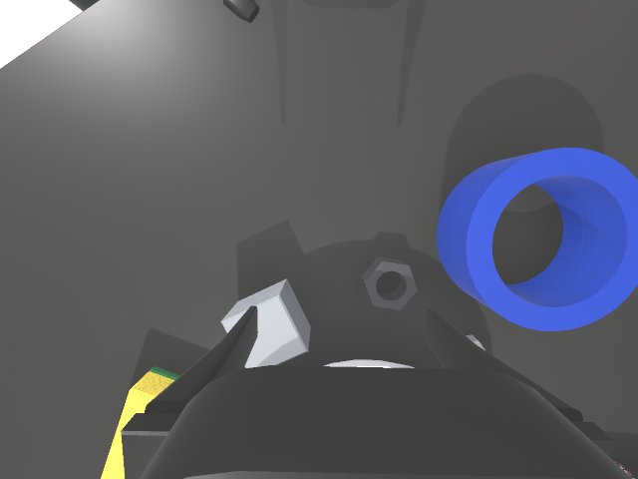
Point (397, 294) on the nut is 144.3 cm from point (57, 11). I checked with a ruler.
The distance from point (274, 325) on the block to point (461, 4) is 31.8 cm.
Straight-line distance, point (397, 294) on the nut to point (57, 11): 144.3 cm.
